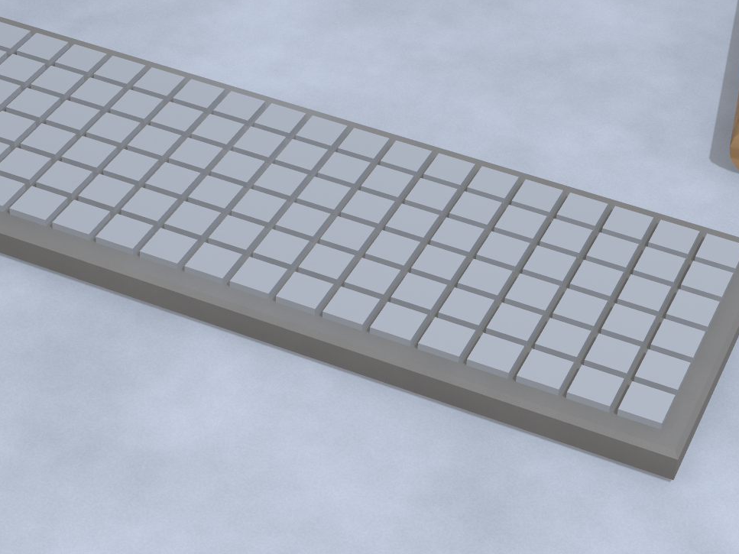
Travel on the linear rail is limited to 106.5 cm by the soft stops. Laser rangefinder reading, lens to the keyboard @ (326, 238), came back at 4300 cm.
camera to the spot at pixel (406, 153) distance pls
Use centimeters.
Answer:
about 76.2 cm
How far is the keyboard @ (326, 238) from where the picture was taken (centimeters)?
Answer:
I think there's been a mix-up: it looks like 71.8 cm, not 4300 cm.
